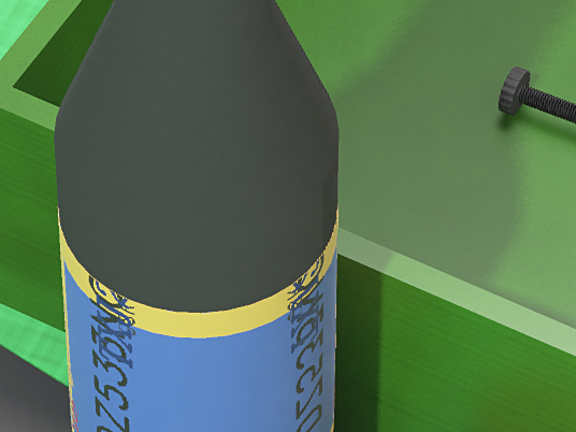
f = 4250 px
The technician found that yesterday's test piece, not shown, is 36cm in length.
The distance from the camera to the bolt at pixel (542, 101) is 107cm.
